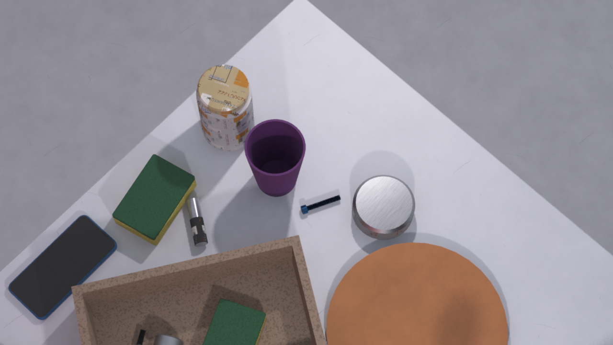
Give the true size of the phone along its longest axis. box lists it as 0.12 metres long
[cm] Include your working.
Physical size = 12.0 cm (as stated)
Answer: 12.0 cm
